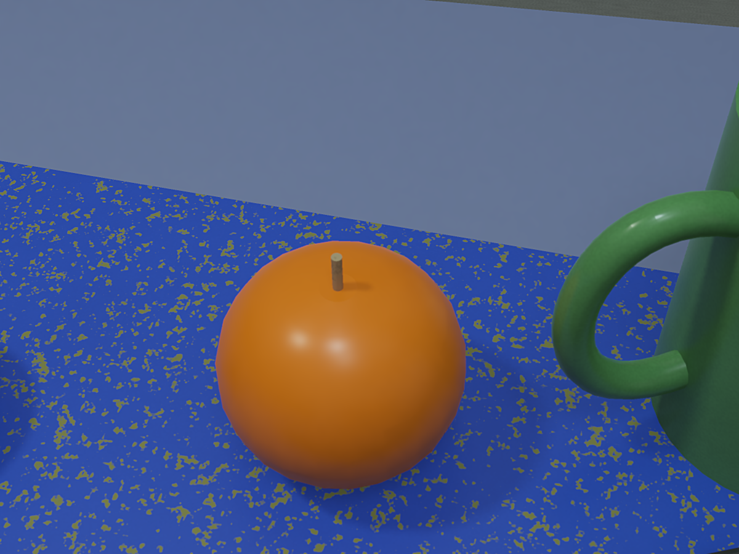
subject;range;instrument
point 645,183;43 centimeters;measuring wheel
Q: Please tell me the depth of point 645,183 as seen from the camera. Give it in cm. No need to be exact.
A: Depth: 43 centimeters.
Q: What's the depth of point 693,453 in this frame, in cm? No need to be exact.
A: The camera is 34 centimeters from point 693,453.
